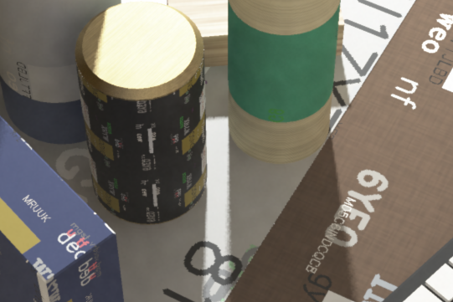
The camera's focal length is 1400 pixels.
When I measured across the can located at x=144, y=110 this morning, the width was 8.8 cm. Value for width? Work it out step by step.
True size = 8.8 cm (given)
There's nothing to calculate: the width is 8.8 cm.
